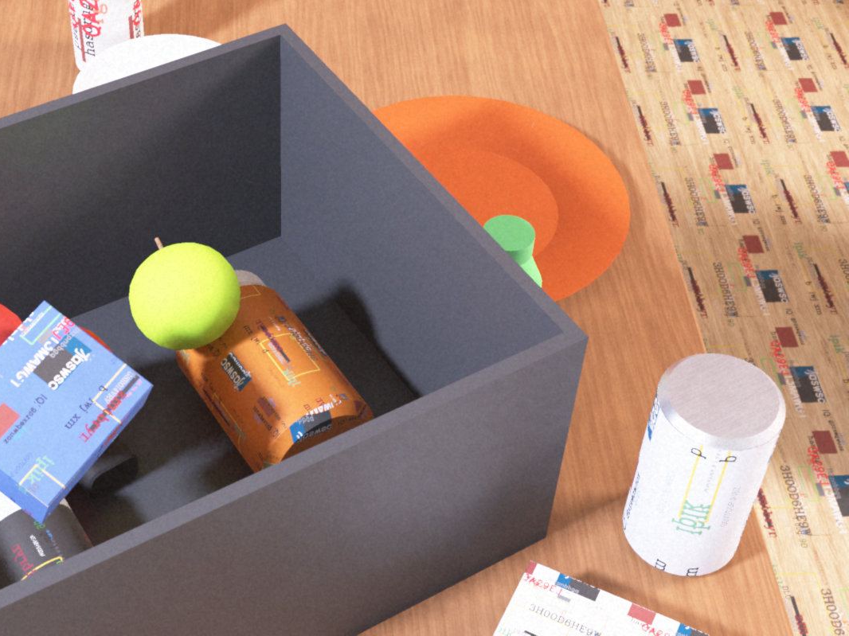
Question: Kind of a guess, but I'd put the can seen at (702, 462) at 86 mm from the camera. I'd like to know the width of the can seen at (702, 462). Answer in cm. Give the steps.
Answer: Depth ≈ 80.3 cm
Opposite edges: (642, 445), (760, 484)
Span in the image = √((760 - 642)² + (484 - 445)²) = 124 px
Focal length ≈ 1510 px
True span = depth × span in the image / focal length = 80.3 × 124 / 1510 = 6.6 cm
